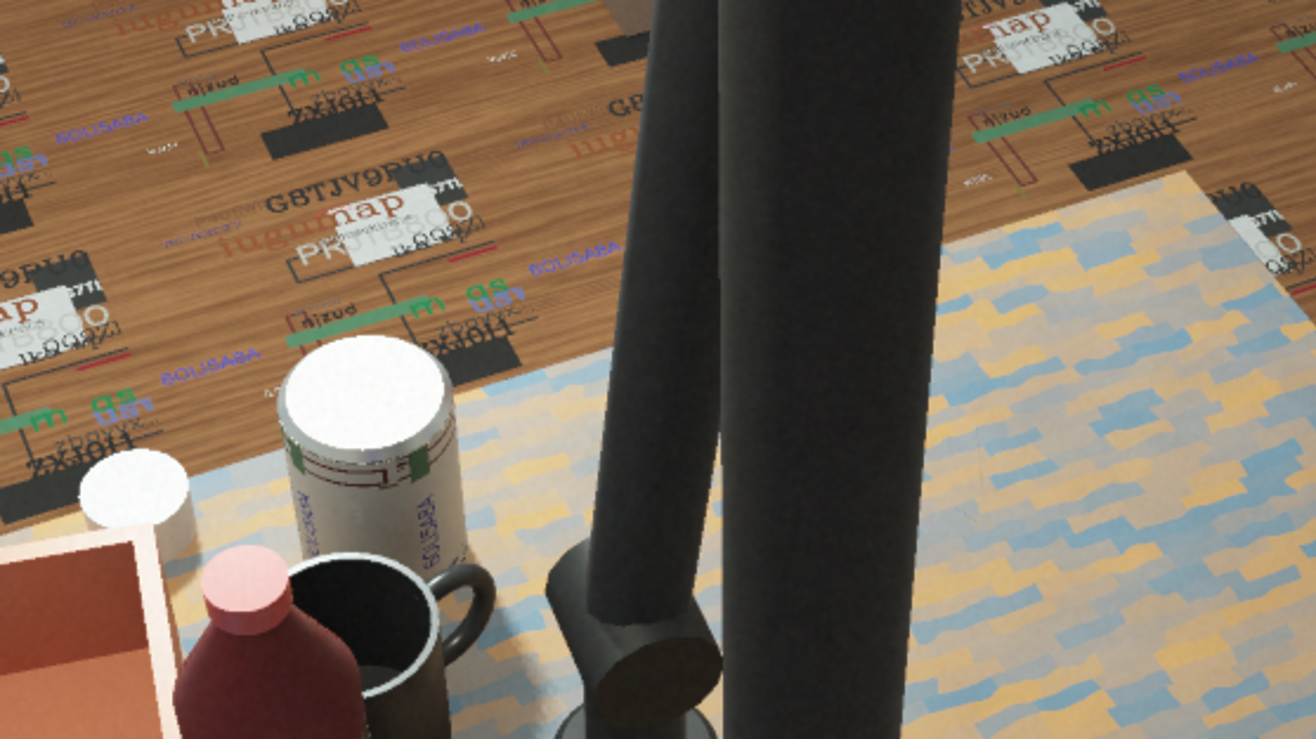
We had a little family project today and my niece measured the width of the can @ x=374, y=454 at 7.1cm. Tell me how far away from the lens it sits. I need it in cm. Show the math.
Actual size ≈ 7.1 cm, as given
Opposite edges: (288, 469), (458, 452)
Apparent size = √((458 − 288)² + (469 − 452)²) = 171 px
Focal length ≈ 2570 px
Depth = focal length × actual size / apparent size = 2570 × 7.1 / 171 = 106.7 cm
